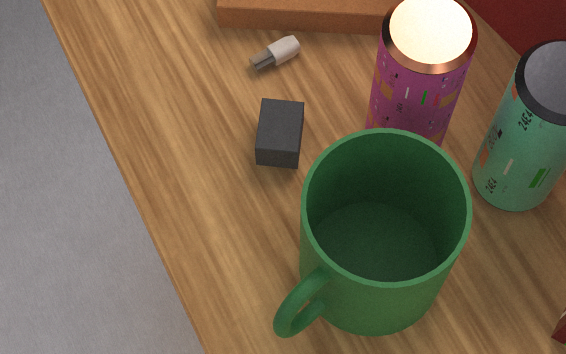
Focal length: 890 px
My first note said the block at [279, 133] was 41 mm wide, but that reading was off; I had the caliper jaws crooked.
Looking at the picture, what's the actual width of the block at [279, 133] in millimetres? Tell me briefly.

Somewhere near 29 mm.

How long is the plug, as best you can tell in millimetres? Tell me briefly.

Approximately 38 mm.

